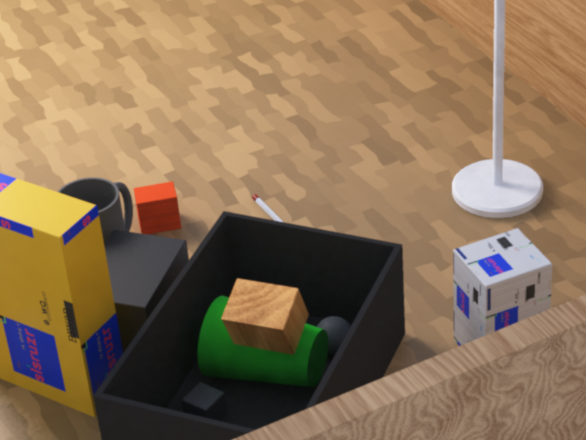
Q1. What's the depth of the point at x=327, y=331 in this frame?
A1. About 1.64 m from the camera.

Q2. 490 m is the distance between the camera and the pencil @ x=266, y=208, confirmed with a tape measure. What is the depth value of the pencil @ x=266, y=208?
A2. I think there's been a mix-up: it looks like 1.87 m, not 490 m.

